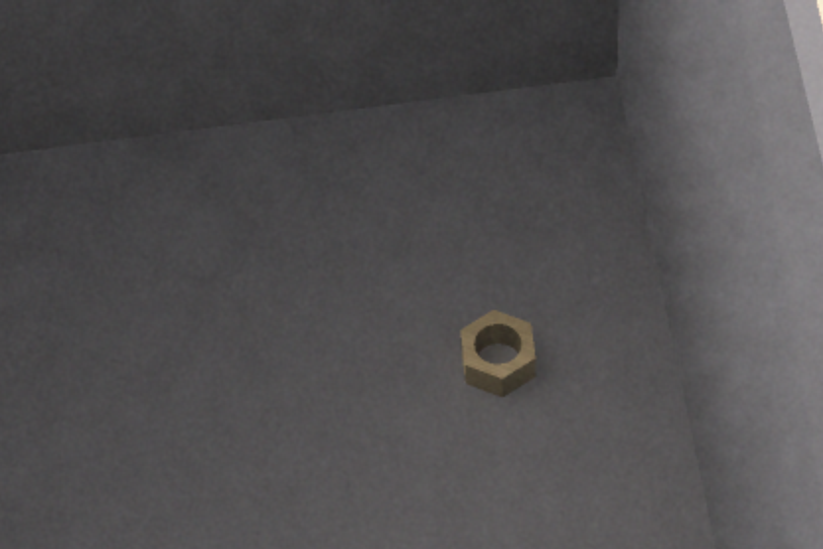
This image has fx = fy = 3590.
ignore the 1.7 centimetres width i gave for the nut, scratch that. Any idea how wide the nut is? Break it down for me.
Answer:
Distance from the camera: about 80.6 cm
Edges: (462, 356), (533, 350)
Size in the image = sqrt((533 - 462)^2 + (356 - 350)^2) = 71 px
Real size = distance from the camera * size in the image / focal length = 80.6 * 71 / 3590 = 1.6 cm
